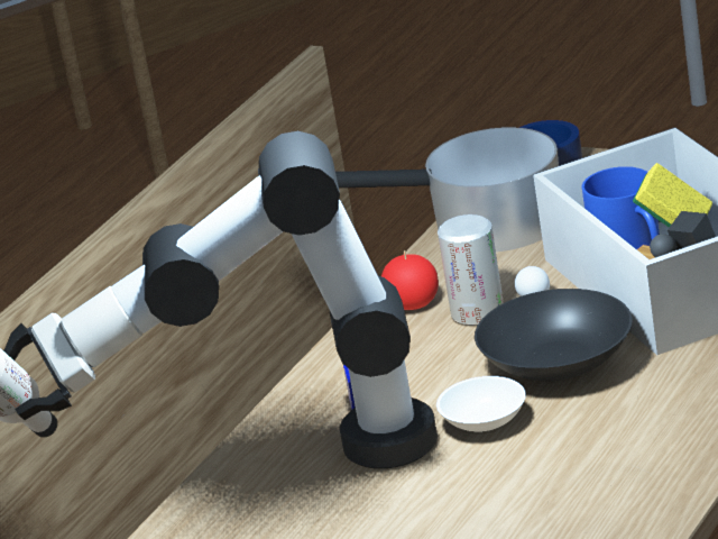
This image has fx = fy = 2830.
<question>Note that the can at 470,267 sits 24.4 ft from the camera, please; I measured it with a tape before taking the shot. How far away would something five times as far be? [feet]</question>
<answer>122</answer>
